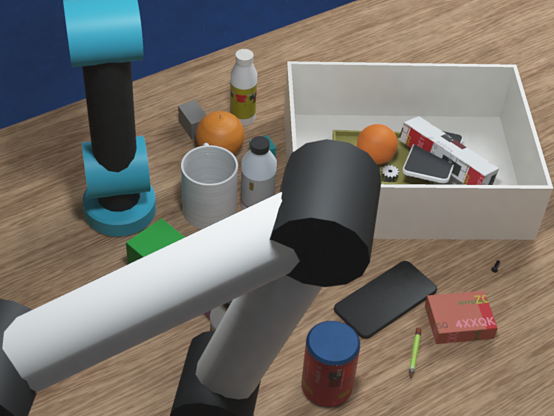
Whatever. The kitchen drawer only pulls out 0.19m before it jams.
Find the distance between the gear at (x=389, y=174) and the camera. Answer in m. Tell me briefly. Approximately 1.74m.
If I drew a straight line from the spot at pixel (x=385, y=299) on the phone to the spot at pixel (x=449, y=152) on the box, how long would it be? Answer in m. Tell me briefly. Just about 0.3m.
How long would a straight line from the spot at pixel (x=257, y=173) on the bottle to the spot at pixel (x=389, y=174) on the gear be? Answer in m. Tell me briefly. Around 0.25m, point to point.
